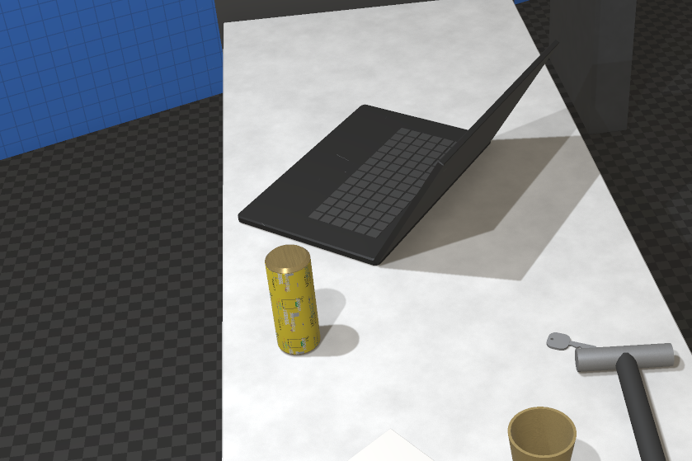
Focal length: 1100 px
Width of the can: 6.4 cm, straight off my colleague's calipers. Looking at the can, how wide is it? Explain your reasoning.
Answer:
True size ≈ 6.4 cm, as given
So the width is 6.4 cm.
